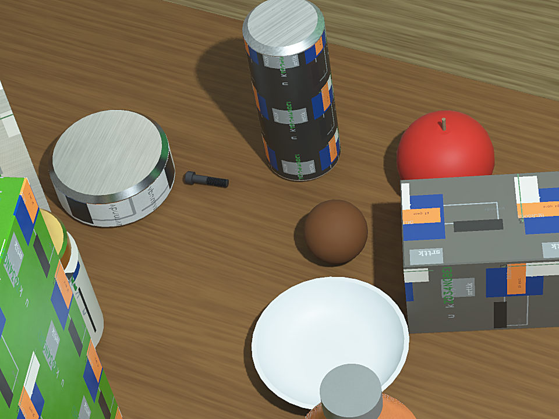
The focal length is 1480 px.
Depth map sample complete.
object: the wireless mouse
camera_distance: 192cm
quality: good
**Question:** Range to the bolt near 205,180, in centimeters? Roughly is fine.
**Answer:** 104

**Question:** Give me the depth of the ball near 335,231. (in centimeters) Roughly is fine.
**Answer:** 96

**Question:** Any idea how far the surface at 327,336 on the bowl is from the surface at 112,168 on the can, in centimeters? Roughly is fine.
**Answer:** 19

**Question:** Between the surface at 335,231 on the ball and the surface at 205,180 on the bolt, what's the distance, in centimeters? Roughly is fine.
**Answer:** 12

